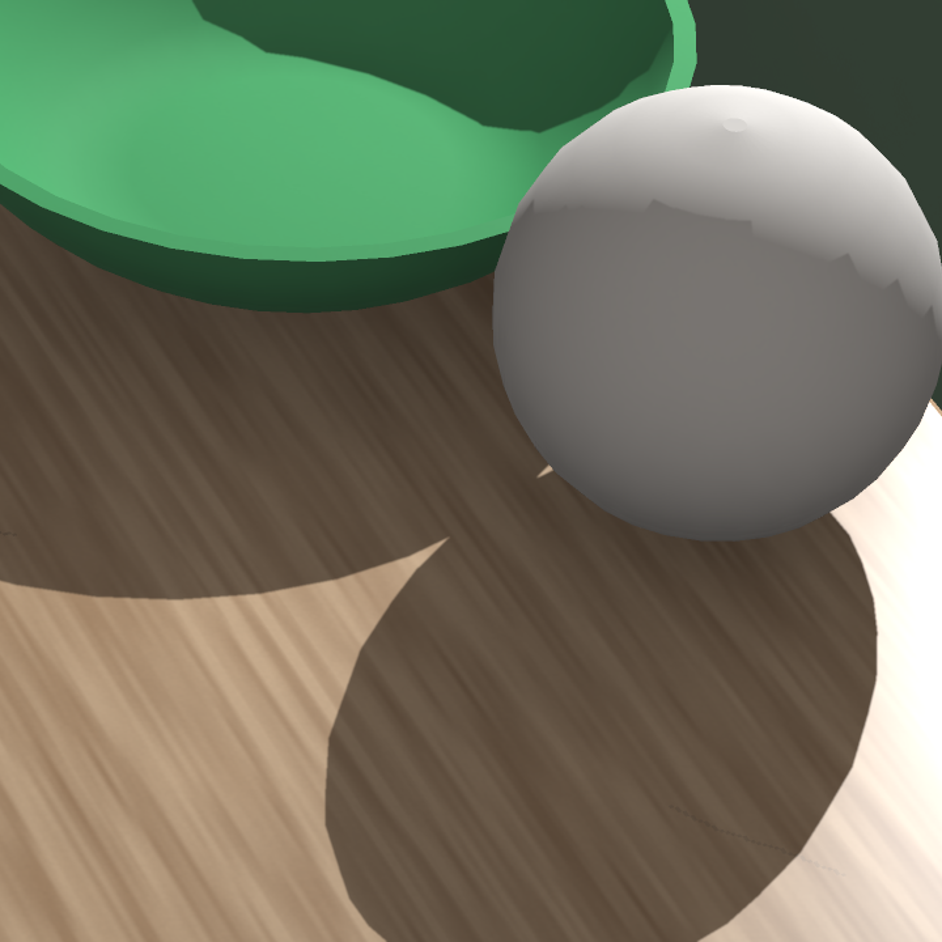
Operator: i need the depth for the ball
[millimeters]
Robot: 698 mm
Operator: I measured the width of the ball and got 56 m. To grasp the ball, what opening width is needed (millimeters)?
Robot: I think there's been a mix-up: it looks like 56 mm, not 56 m.
